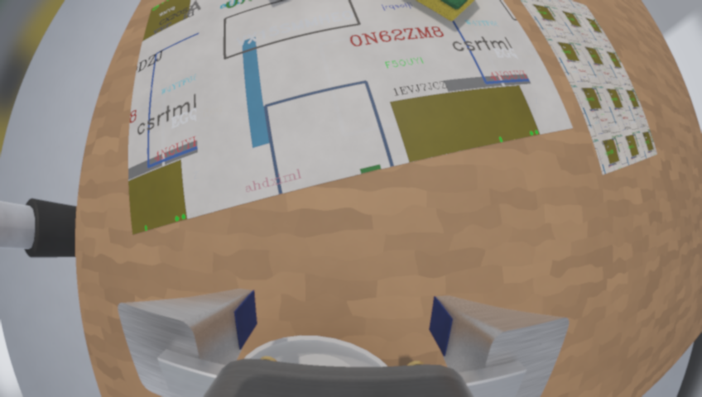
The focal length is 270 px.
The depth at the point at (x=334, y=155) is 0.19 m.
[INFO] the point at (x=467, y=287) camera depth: 0.177 m
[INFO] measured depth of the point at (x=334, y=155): 0.19 m
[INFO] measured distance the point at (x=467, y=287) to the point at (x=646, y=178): 0.312 m
